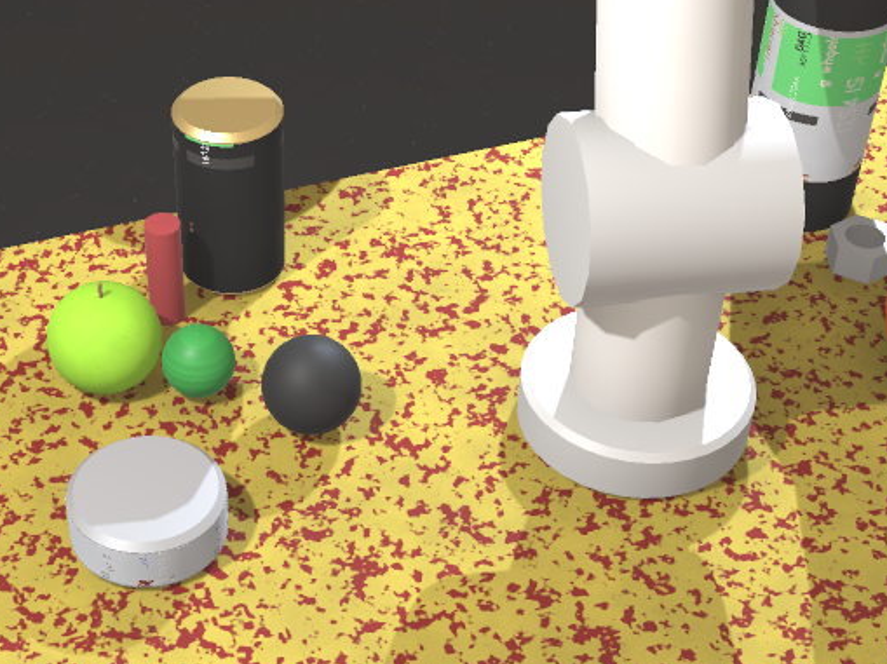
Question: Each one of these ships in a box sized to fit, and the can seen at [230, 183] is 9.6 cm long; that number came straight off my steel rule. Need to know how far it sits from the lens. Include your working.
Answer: Actual size ~ 9.6 cm (your figure)
Edges: (226, 77), (229, 293)
Size in the image = sqrt((229 - 226)**2 + (293 - 77)**2) = 216 px
Focal length ~ 1840 px
Depth = focal length * actual size / size in the image = 1840 * 9.6 / 216 = 81.8 cm
